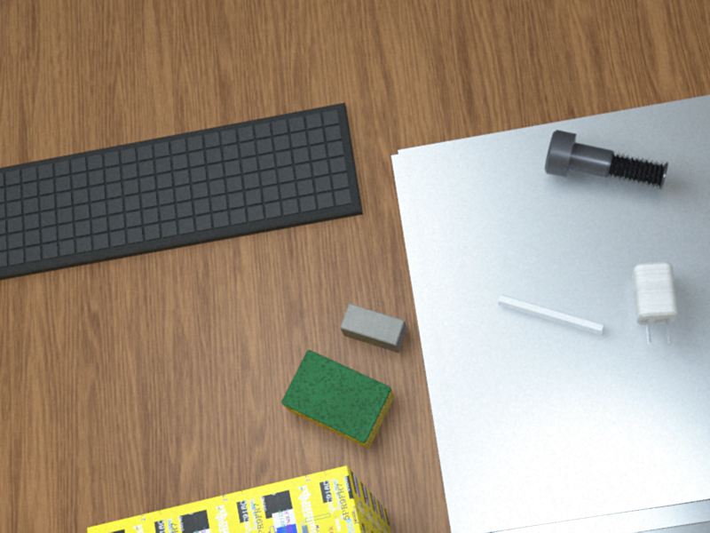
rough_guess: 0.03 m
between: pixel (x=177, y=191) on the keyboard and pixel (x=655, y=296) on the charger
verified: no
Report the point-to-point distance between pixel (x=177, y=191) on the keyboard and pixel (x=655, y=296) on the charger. 0.638 m
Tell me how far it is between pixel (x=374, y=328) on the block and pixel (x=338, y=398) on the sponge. 0.079 m
